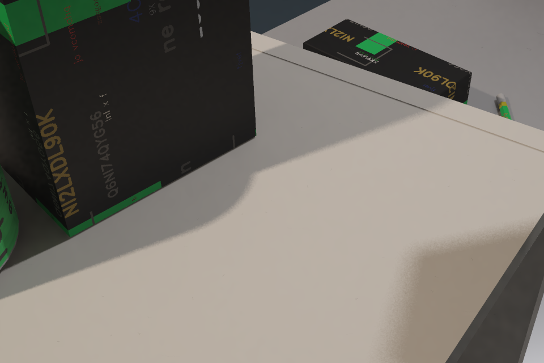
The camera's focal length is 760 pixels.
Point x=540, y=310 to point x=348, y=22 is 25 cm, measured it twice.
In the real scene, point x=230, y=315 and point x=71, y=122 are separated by 6.7 cm, point to point.
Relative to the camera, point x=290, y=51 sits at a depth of 29.9 cm.
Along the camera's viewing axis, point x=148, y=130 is 22.4 cm out.
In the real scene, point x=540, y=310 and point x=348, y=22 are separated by 25 cm, point to point.
